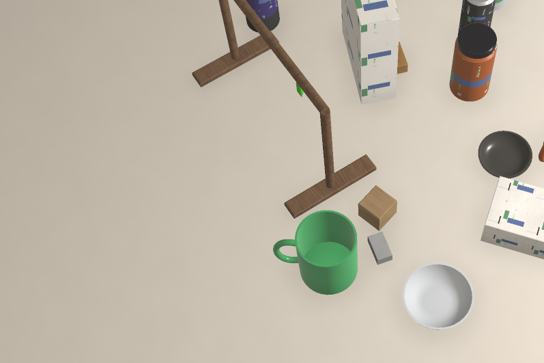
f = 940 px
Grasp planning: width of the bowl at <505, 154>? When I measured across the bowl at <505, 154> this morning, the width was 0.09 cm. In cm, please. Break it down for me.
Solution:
0.09 cm can't be right, so I'll go by the picture.
Depth ≈ 153.5 cm
Opposite edges: (478, 154), (532, 154)
Size in the image = 532 - 478 = 54 px
Real size = depth · size in the image / focal length = 153.5 · 54 / 940 = 8.8 cm
